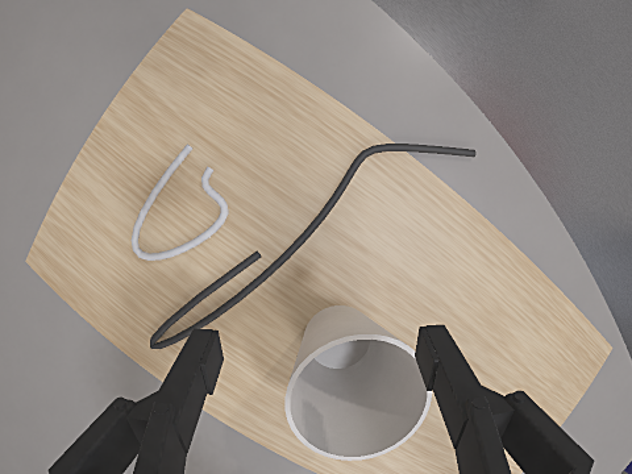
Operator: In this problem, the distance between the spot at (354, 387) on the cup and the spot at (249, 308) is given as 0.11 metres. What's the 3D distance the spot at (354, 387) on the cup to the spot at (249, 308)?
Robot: 0.11 metres
